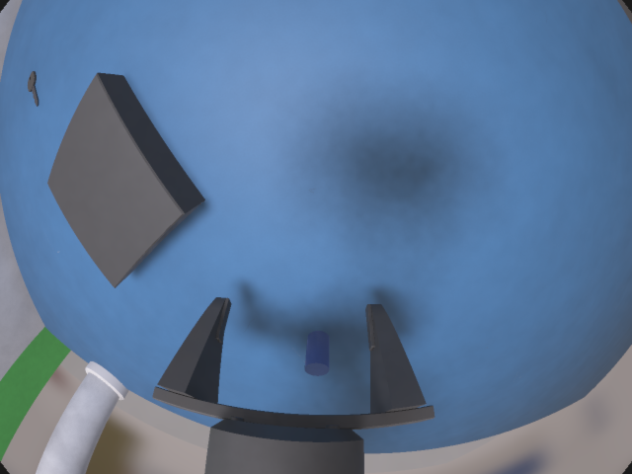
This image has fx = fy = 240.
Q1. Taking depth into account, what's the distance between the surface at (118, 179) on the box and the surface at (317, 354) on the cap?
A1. approx. 15.3 cm

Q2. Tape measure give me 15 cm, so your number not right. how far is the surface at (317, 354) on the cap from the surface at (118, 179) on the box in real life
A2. 15 cm

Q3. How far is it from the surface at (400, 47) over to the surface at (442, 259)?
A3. approx. 11.6 cm

